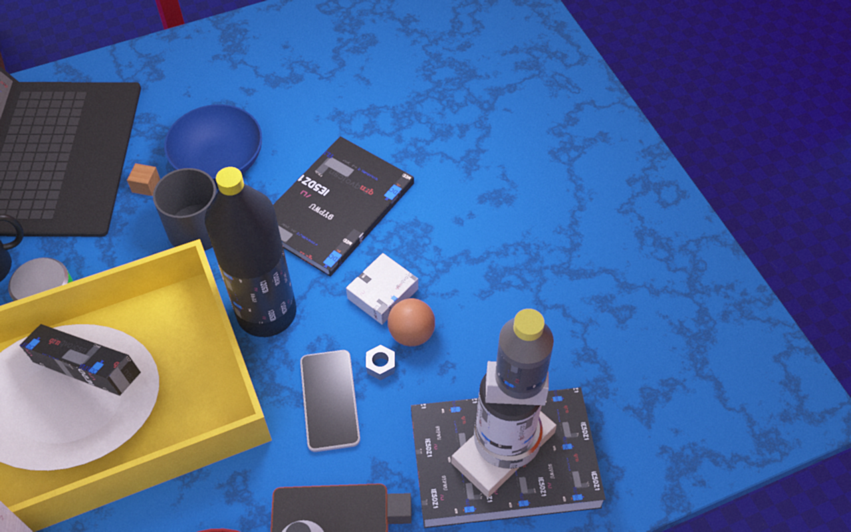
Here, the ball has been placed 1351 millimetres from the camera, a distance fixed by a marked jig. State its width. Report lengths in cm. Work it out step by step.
Depth = 135.1 cm (as stated)
Edges: (394, 339), (427, 306)
Size in the image = √((427 − 394)² + (339 − 306)²) = 47 px
Focal length ≈ 980 px
Physical size = depth × size in the image ÷ focal length = 135.1 × 47 ÷ 980 = 6.5 cm
